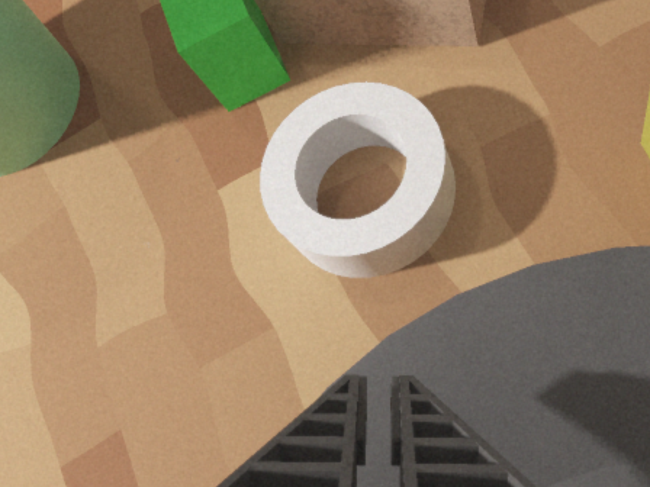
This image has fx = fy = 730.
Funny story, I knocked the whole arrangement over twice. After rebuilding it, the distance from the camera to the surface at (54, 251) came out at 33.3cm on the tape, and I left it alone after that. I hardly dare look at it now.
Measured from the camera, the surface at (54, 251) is 33.3cm away.
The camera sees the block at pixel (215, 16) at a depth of 29cm.
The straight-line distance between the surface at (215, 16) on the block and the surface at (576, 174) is 15.3cm.
